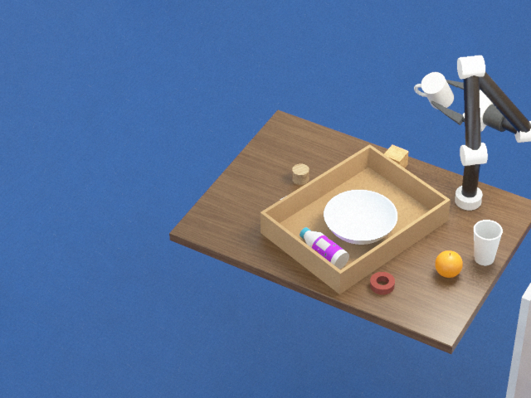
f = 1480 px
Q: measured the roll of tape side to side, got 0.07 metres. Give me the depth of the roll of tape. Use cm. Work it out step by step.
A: True size = 7.0 cm (given)
Endpoints: (370, 283), (394, 283)
Size in the image = 394 − 370 = 24 px
Depth = focal length × true size / size in the image = 1480 × 7.0 / 24 = 431.7 cm
